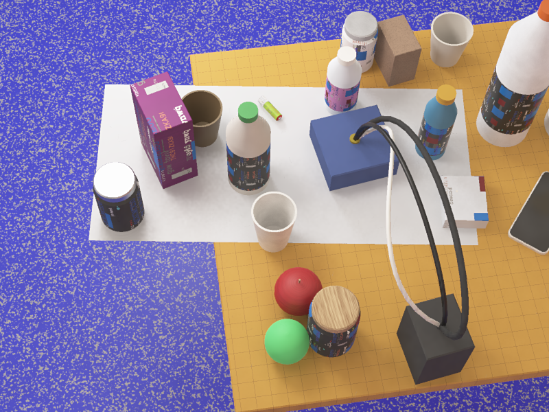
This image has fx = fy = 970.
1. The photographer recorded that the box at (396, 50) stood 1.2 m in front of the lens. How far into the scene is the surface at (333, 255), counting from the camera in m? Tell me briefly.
Relative to the camera, the surface at (333, 255) sits at a depth of 1.14 m.
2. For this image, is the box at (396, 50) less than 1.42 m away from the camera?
Yes.
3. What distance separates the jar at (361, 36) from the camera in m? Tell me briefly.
The jar at (361, 36) is at a depth of 1.19 m.
